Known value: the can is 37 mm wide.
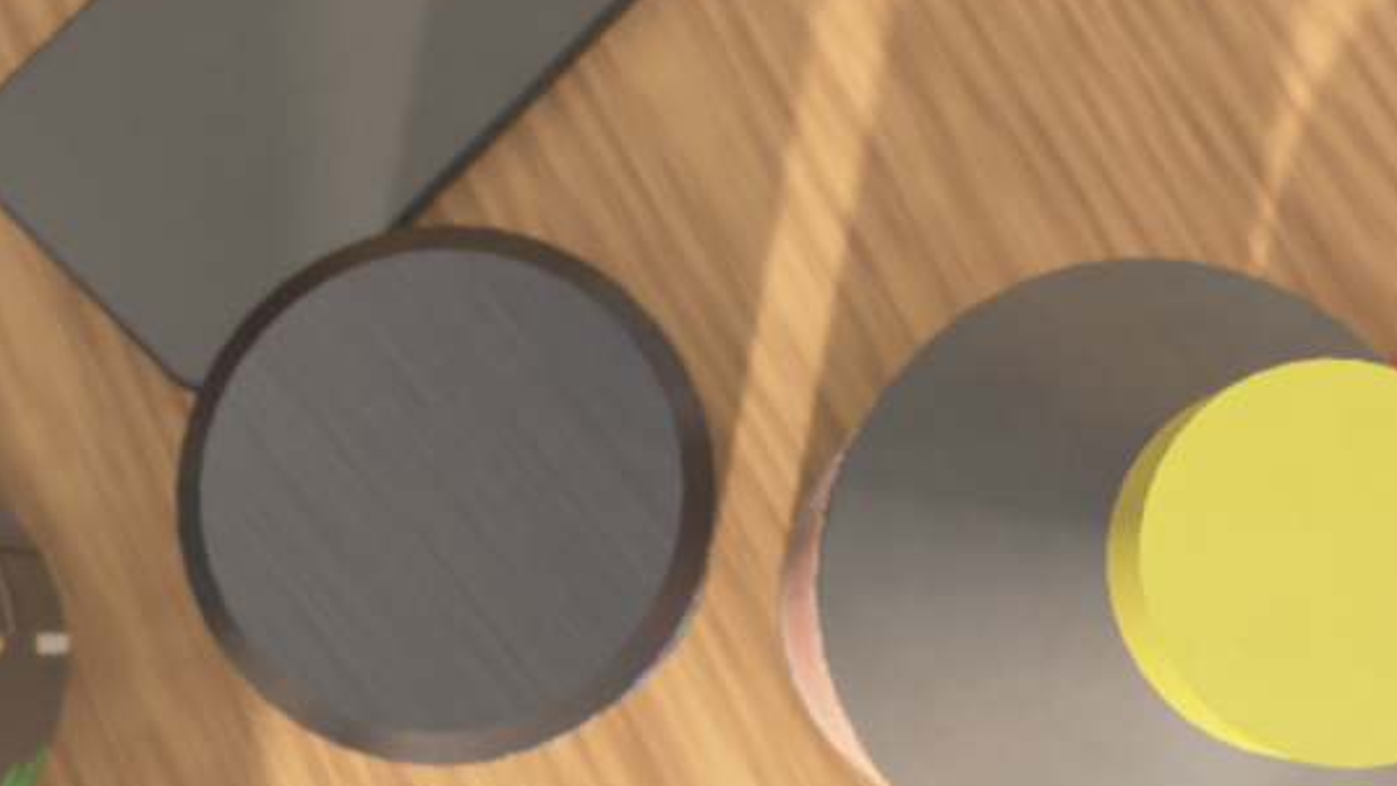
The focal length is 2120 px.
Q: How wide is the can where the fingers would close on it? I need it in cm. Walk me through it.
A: Real span = 3.7 cm (as stated)
So the width is 3.7 cm.
